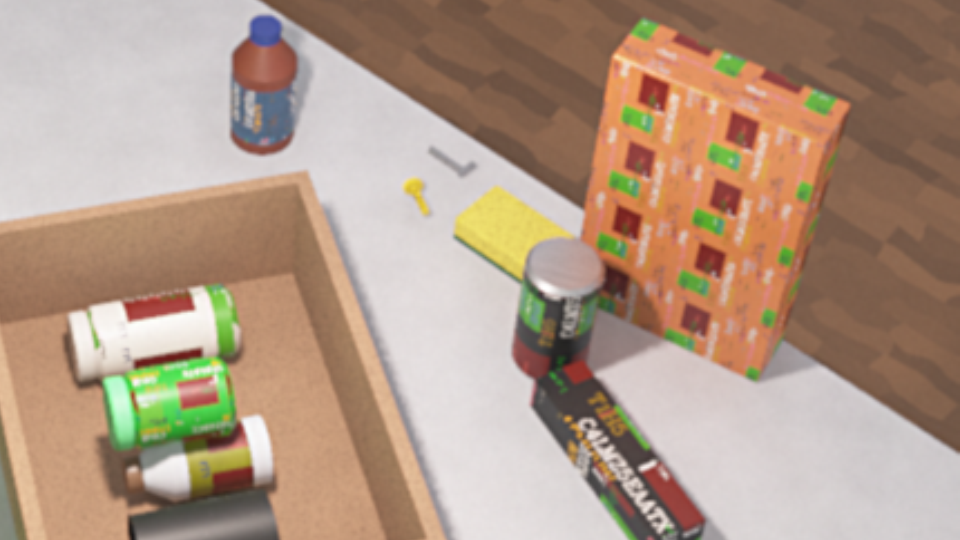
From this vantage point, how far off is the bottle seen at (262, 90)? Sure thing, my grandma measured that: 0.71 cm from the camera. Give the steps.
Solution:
0.71 cm can't be right, so I'll go by the picture.
Real size ≈ 5.9 cm
Endpoints: (231, 84), (295, 84)
Size in pixels = 295 − 231 = 64 px
Focal length ≈ 2240 px
Distance = focal length × real size ÷ size in pixels = 2240 × 5.9 ÷ 64 = 206.5 cm
